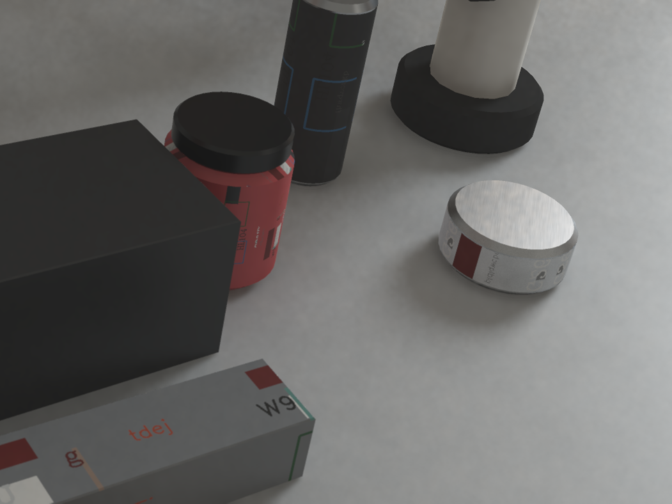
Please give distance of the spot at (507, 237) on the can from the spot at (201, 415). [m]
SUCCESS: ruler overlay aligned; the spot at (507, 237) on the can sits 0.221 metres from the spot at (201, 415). 0.221 metres
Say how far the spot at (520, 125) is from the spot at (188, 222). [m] 0.302 metres
